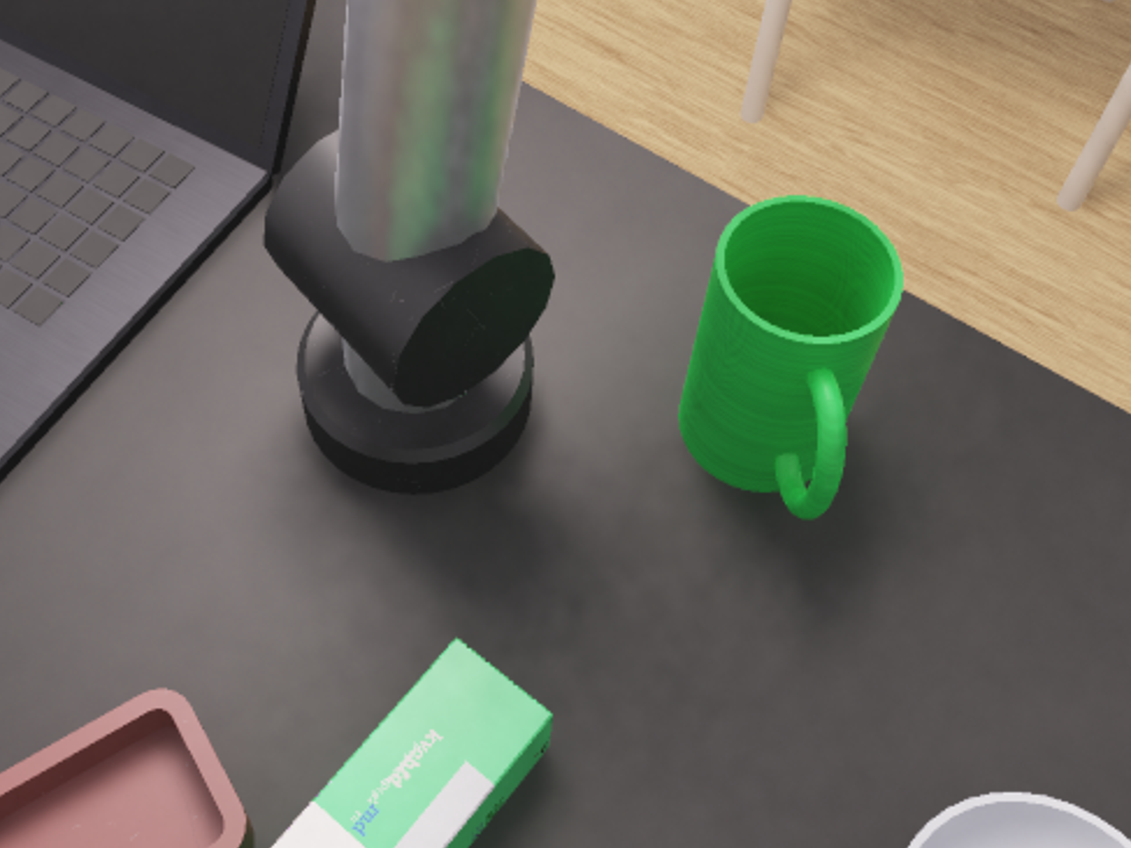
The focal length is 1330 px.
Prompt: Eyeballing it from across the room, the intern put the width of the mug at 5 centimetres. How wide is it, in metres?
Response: 0.065 metres

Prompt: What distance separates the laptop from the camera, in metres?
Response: 0.678 metres

